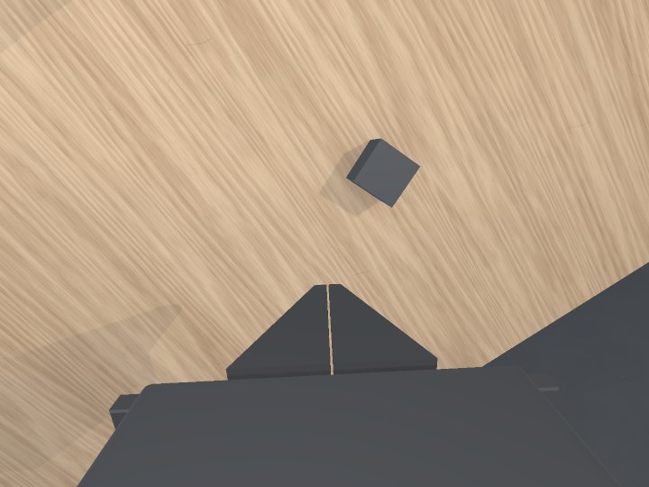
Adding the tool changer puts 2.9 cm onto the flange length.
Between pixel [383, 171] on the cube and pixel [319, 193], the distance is 6.7 cm.
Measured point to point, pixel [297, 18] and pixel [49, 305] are 34 cm apart.
